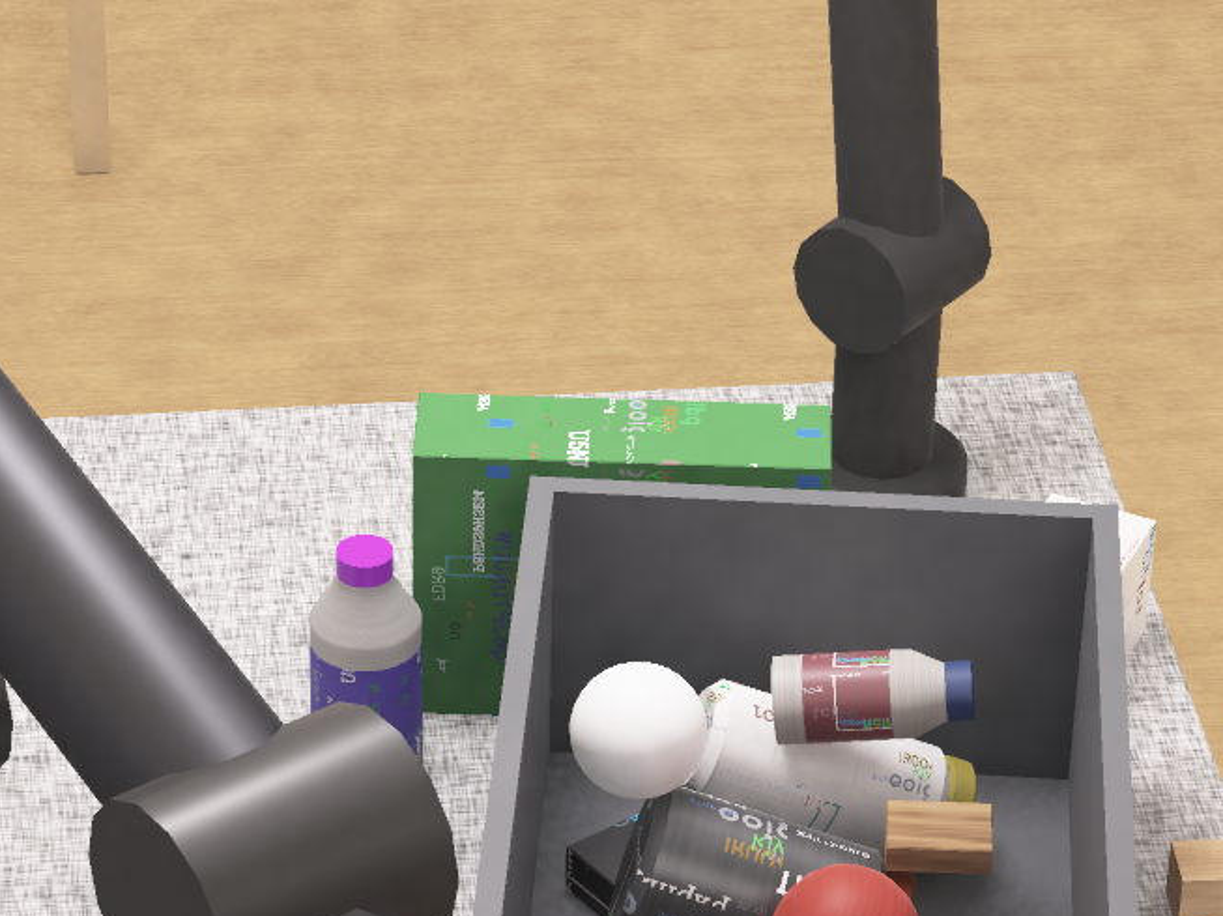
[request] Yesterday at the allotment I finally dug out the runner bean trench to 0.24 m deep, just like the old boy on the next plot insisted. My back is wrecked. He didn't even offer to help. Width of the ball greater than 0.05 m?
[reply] Yes.
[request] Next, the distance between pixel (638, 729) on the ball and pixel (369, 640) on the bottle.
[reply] 0.22 m.
